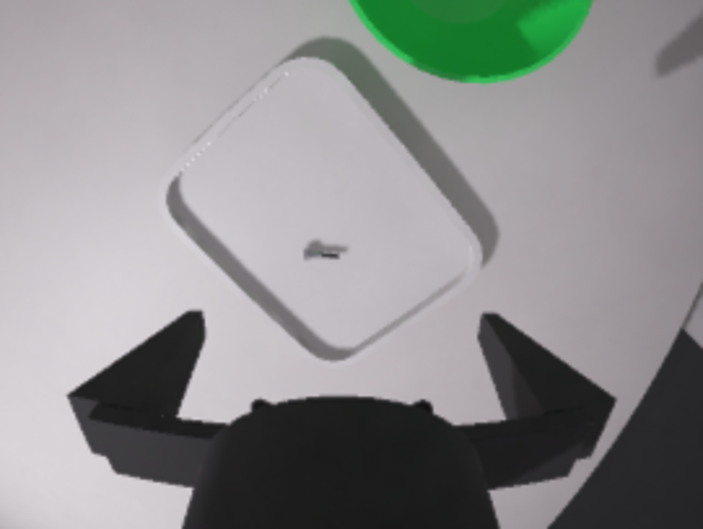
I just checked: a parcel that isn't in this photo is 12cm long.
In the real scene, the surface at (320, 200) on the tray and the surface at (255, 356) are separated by 12.5cm, point to point.
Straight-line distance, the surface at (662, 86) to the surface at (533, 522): 44.9cm.
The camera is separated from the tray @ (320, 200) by 25.1cm.
